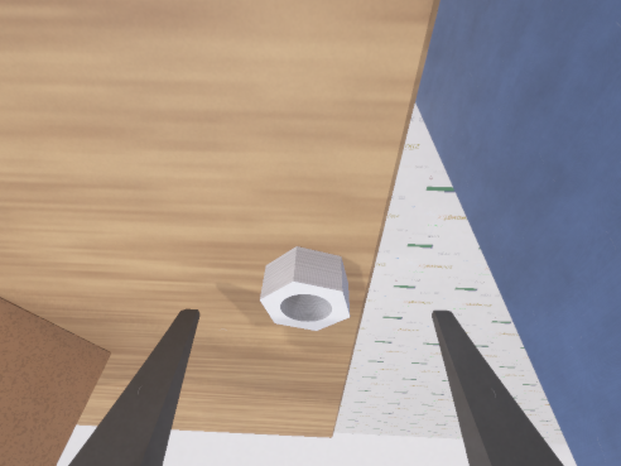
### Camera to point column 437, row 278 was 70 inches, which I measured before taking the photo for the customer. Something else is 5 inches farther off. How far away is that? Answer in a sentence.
It works out to 75 inches.

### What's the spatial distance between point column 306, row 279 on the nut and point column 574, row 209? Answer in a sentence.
I get 16.7 inches.

